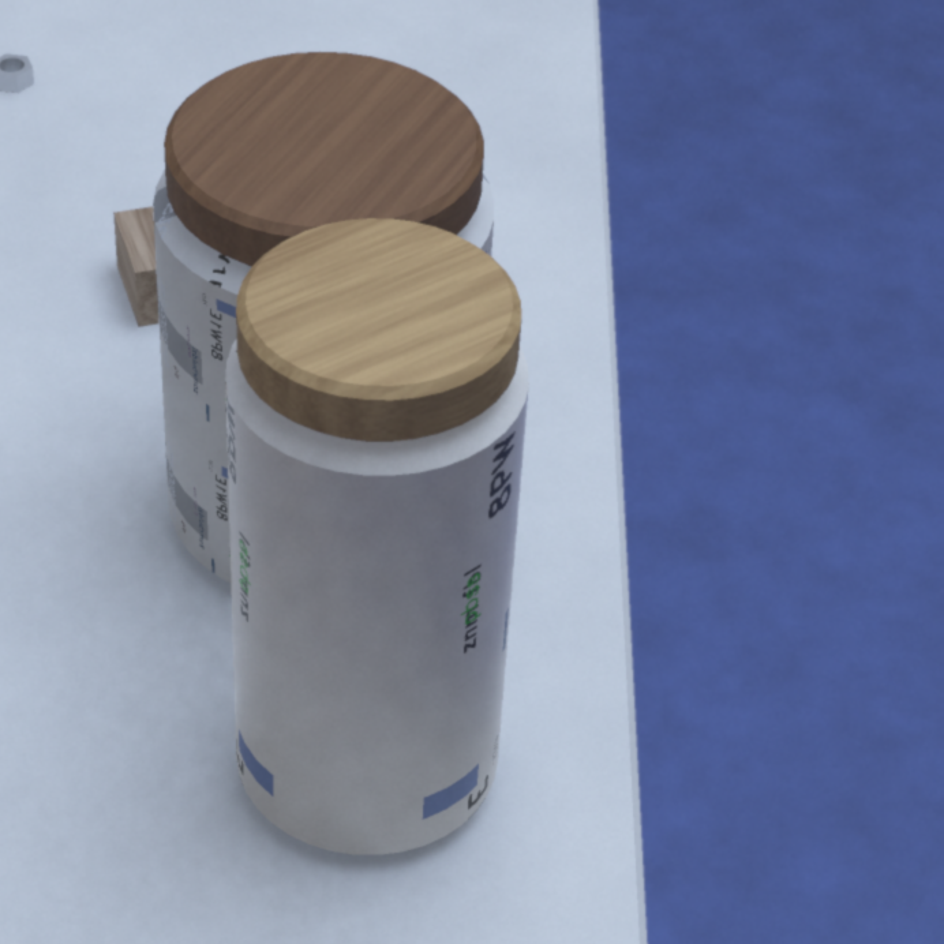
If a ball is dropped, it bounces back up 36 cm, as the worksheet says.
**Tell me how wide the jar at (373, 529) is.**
6.2 cm

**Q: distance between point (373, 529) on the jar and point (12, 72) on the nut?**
36.3 cm

